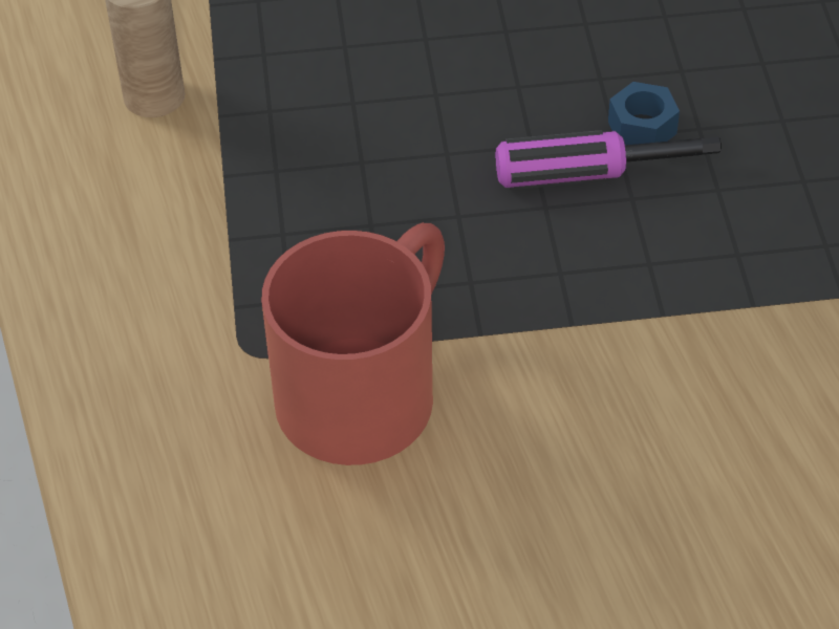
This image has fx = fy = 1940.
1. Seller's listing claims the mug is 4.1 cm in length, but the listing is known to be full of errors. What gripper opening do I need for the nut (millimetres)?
37mm
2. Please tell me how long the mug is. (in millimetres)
107mm
